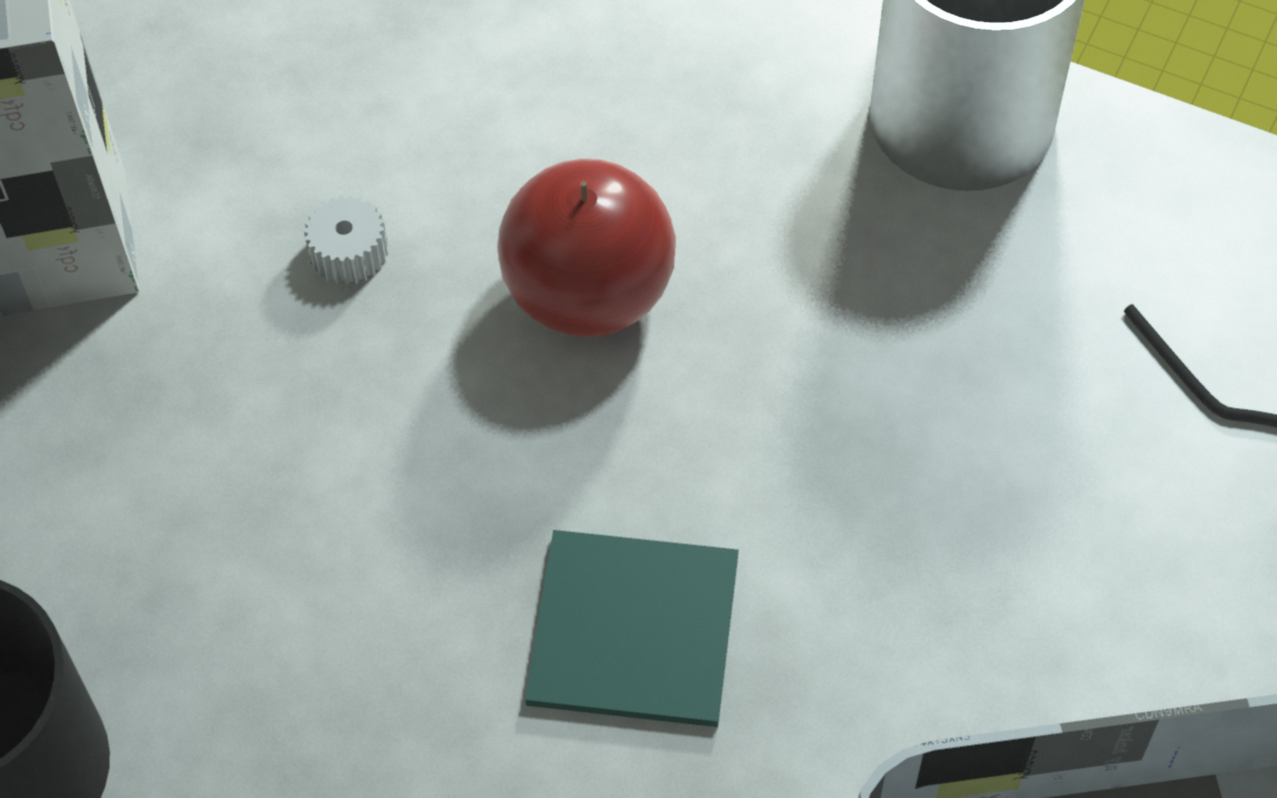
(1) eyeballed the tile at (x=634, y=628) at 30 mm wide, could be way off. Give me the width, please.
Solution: 74 mm
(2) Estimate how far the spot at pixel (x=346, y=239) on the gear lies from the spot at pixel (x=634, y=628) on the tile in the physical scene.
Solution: 216 mm
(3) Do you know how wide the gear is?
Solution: 34 mm
